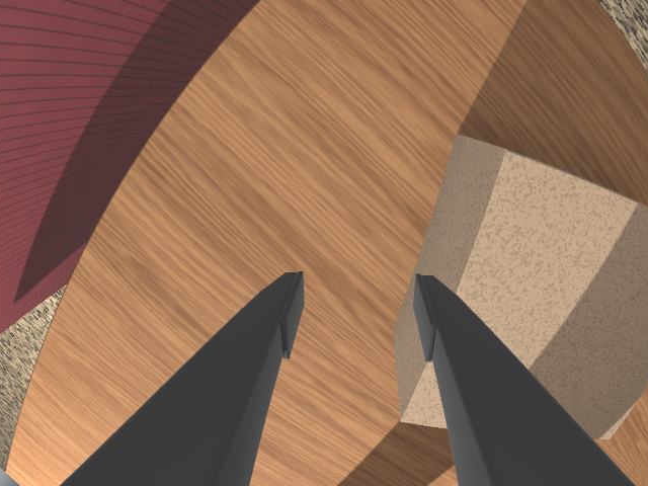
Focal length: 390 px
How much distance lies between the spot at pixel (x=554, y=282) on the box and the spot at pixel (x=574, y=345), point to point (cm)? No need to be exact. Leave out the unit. 4
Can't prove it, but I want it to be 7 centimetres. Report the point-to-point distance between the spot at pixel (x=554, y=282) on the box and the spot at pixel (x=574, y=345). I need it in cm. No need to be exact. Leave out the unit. 4
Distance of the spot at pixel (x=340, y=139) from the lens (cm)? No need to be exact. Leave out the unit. 25
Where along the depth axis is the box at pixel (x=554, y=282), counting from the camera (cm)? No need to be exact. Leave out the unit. 16
